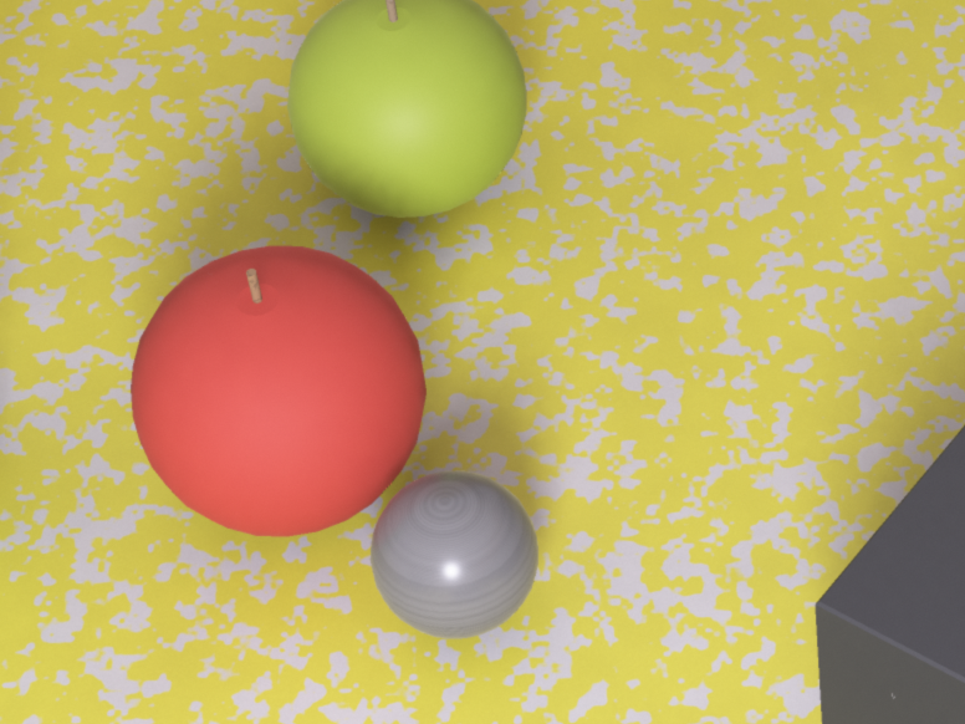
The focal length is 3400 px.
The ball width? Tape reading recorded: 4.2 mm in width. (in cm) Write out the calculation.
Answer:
4.2 mm can't be right, so I'll go by the picture.
Depth: about 85.5 cm
Opposite edges: (371, 554), (537, 554)
Size in pixels = 537 - 371 = 166 px
True size = depth * size in pixels / focal length = 85.5 * 166 / 3400 = 4.2 cm
